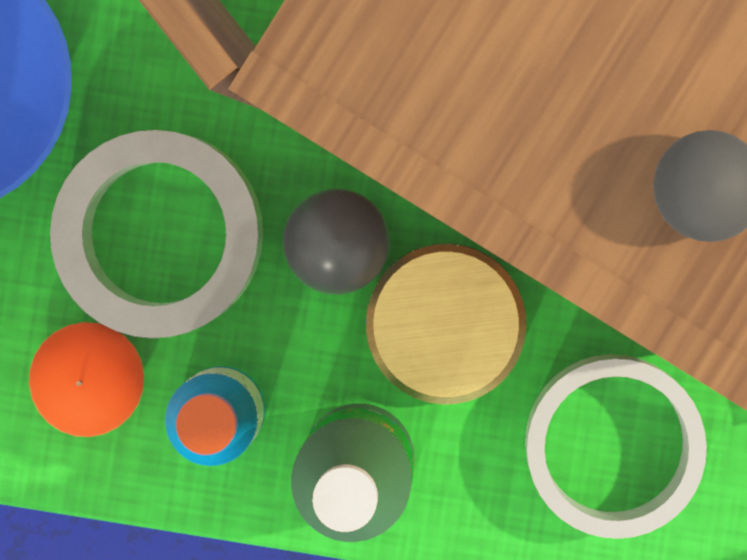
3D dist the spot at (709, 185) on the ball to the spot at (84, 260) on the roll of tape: 0.58 metres
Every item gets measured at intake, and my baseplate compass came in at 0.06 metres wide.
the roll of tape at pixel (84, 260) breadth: 0.11 metres
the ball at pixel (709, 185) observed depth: 1.24 metres
